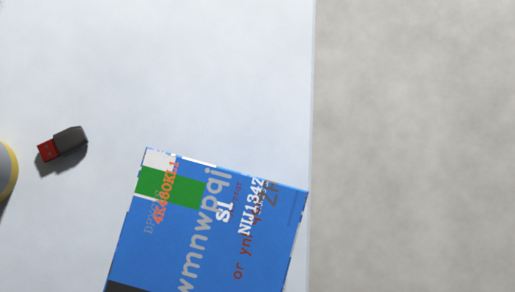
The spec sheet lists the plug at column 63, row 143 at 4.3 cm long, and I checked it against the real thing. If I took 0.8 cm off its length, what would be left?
3.5 cm
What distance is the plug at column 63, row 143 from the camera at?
67.5 cm
